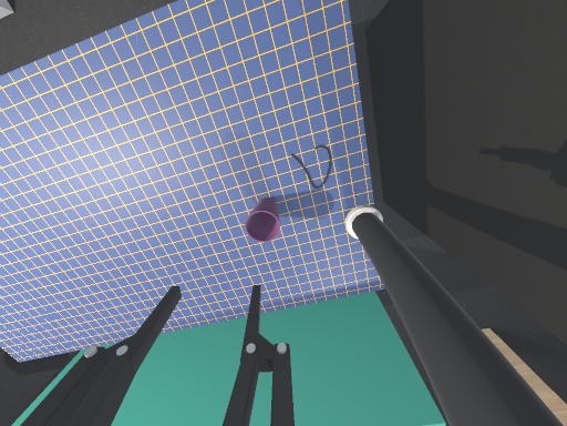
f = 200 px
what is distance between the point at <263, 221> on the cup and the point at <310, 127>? ~23.8 cm
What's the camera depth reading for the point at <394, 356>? ~58.7 cm
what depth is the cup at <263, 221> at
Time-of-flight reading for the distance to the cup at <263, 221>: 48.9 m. It looks closer to 48.9 cm, so I'd double-check that 48.9 m.
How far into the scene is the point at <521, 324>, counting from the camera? ~148 cm
